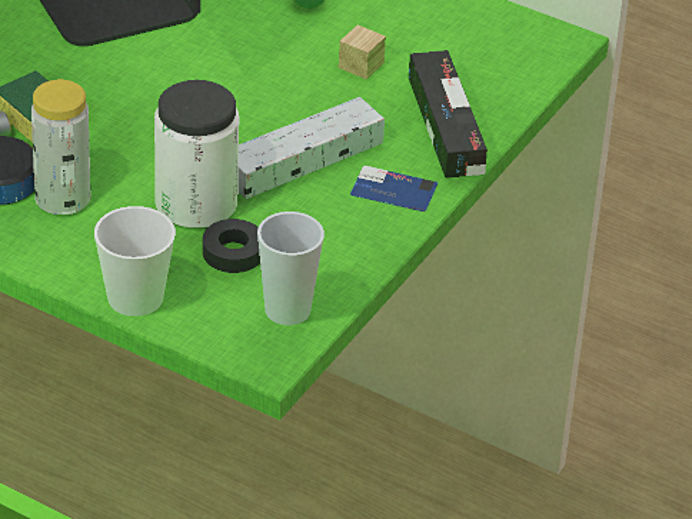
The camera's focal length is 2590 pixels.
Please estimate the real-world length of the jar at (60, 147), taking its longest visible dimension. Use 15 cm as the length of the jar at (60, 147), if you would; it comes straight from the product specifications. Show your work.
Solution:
True span = 15.0 cm (as stated)
Answer: 15.0 cm
